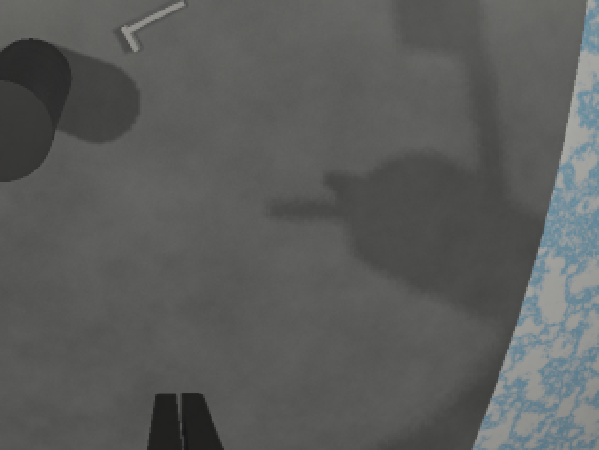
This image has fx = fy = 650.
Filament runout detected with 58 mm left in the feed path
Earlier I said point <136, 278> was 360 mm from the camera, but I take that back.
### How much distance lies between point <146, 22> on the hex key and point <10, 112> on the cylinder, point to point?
100 mm.

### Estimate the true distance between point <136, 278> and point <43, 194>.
74 mm.

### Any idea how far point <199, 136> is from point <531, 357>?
1425 mm.

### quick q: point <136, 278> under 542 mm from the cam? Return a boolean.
True

